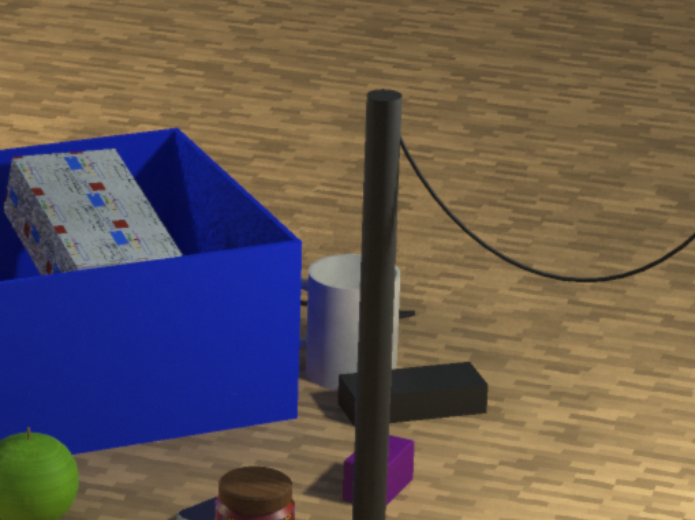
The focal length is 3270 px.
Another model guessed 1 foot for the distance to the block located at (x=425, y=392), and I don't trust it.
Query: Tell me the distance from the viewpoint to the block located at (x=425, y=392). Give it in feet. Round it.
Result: 10
